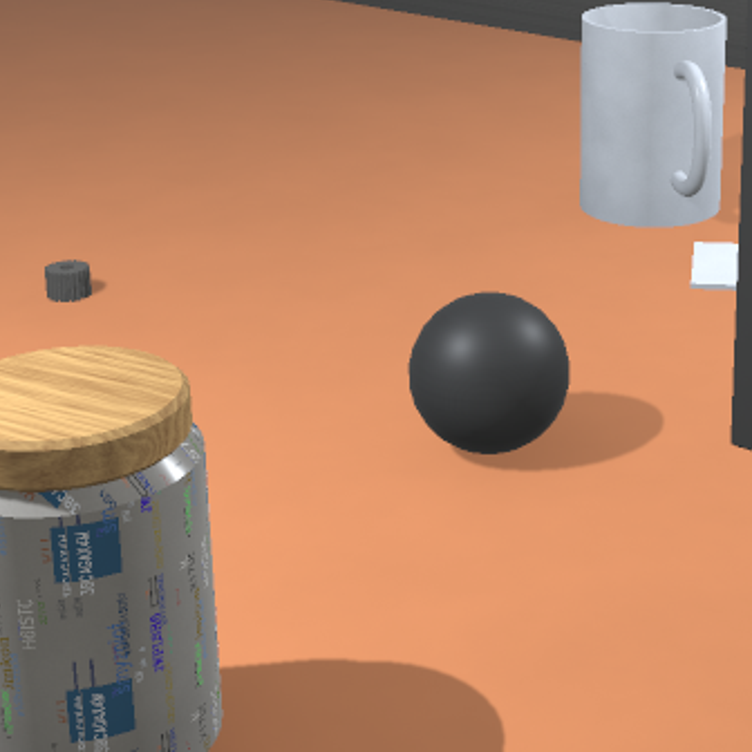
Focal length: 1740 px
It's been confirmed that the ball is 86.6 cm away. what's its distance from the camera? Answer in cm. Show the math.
Depth = 86.6 cm (your figure)
There's nothing to calculate: the depth is 86.6 cm.
